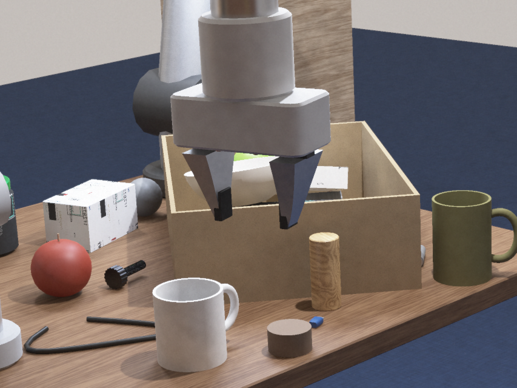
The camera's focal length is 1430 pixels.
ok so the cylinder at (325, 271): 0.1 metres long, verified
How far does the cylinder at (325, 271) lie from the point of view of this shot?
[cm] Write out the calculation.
True span = 10.0 cm (as stated)
Endpoints: (323, 232), (326, 310)
Span in the image = √((326 − 323)² + (310 − 232)²) = 78 px
Distance from the camera = focal length × true span ÷ span in the image = 1430 × 10.0 ÷ 78 = 183.3 cm
